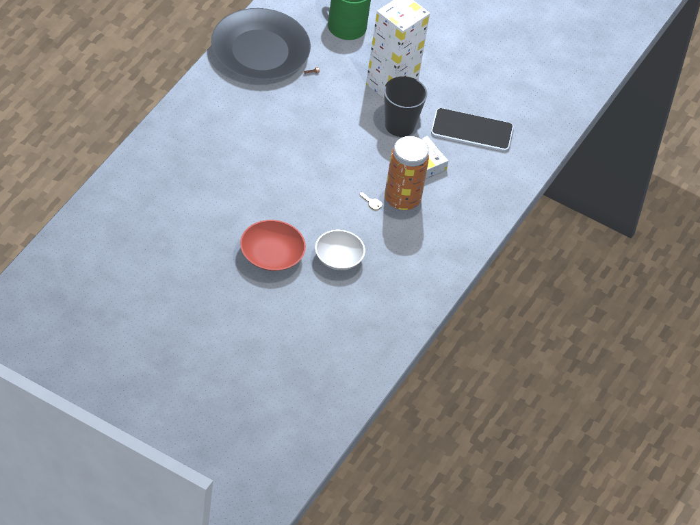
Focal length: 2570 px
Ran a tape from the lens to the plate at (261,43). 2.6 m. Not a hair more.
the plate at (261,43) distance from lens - 2.6 m
